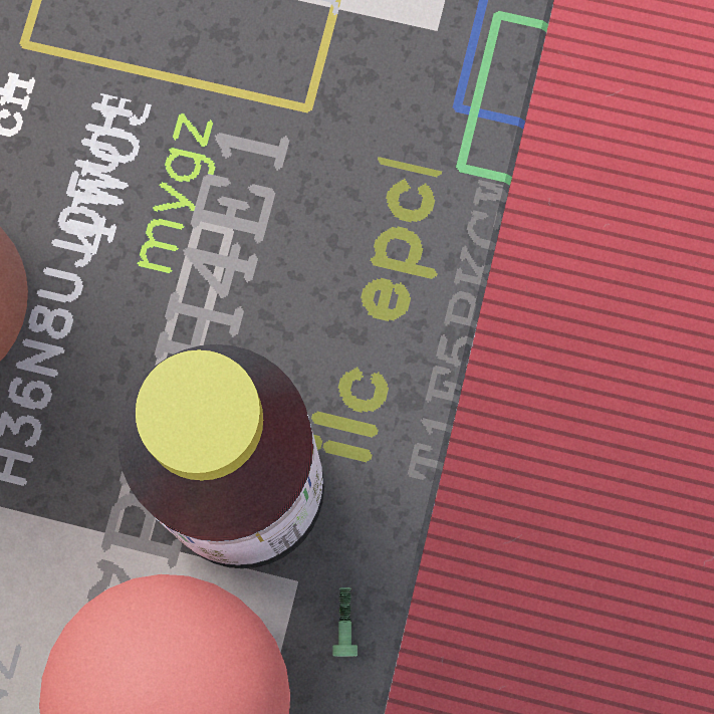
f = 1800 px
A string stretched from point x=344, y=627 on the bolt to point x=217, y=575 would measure 1.7 inches.
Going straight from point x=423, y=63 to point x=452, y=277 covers 2.9 inches.
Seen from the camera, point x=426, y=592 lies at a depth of 58.2 inches.
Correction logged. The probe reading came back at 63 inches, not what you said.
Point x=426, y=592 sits 63 inches from the camera.
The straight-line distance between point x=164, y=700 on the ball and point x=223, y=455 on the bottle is 3.9 inches.
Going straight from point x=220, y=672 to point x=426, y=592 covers 42.4 inches.
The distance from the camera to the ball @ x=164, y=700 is 20.8 inches.
